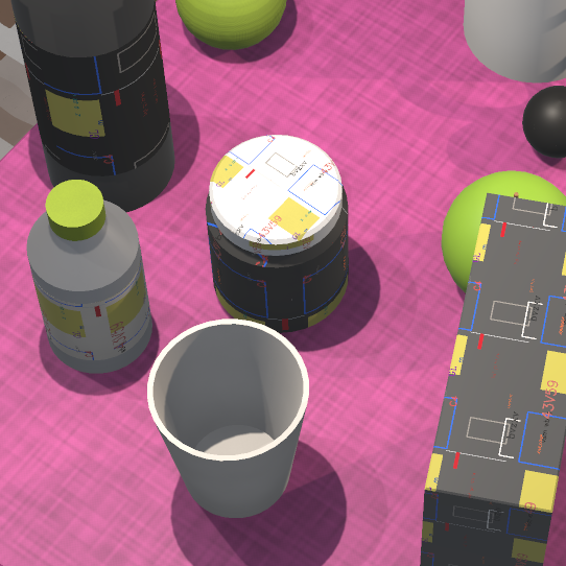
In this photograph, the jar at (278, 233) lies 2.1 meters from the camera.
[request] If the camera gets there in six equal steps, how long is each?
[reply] 0.35 meters
